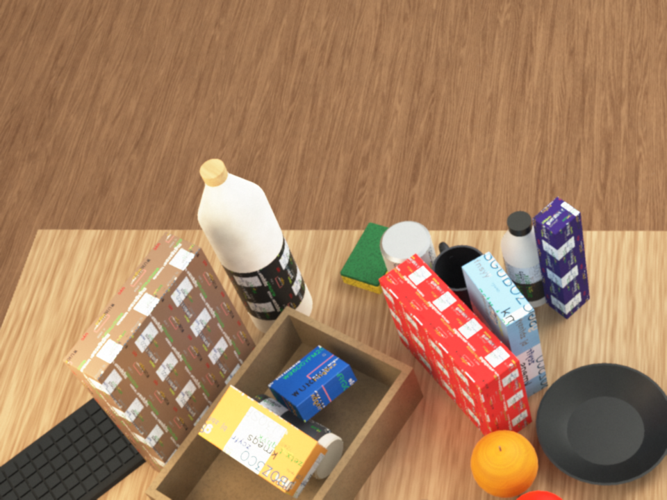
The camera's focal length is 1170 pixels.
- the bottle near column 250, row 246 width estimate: 0.3 ft.
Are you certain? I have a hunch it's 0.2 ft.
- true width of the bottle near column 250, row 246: 0.3 ft.
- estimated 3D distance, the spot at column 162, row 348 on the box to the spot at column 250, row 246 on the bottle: 0.6 ft.
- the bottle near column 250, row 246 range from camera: 4.7 ft.
